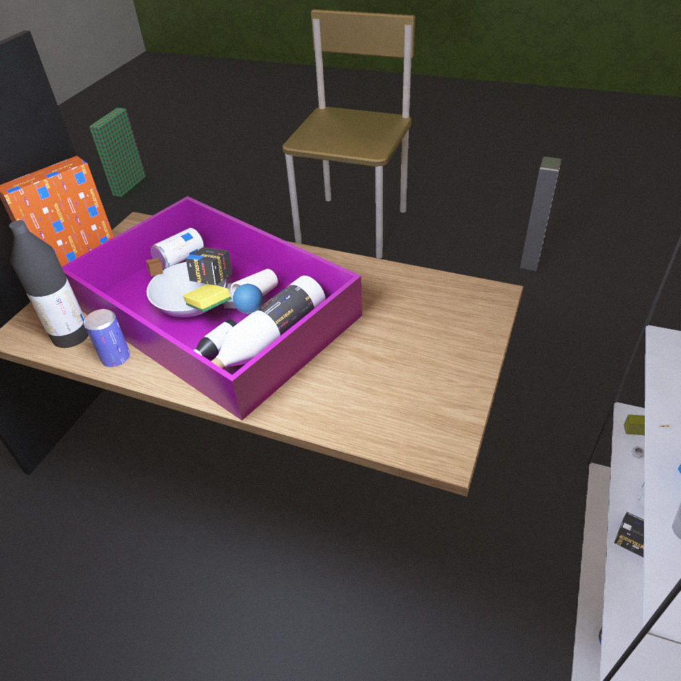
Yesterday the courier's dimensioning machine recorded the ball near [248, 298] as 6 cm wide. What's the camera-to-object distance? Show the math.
Physical size = 6.0 cm (from the question)
Opposite edges: (233, 298), (263, 298)
Size in pixels = 263 - 233 = 30 px
Focal length ≈ 610 px
Distance from the camera = focal length * physical size / size in pixels = 610 * 6.0 / 30 = 122.0 cm
